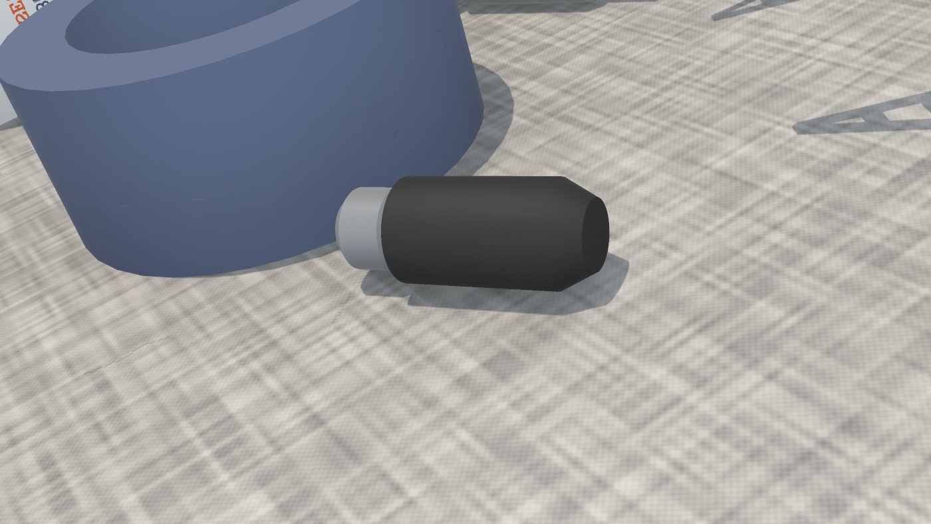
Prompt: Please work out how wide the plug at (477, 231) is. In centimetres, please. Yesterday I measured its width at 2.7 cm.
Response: 2.7 cm

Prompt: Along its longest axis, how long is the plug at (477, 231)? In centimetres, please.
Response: 7 cm

